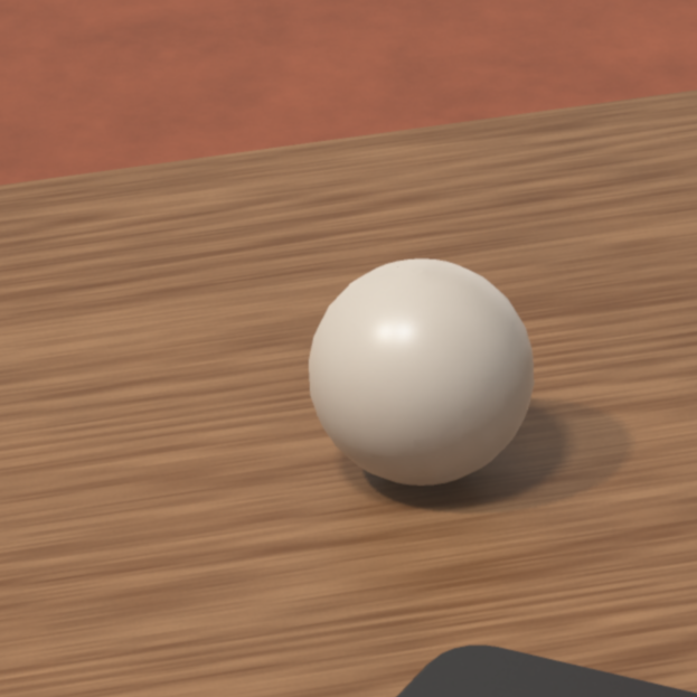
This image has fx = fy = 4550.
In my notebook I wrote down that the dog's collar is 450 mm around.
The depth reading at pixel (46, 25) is 3526 mm.
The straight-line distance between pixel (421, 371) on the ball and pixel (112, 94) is 2492 mm.
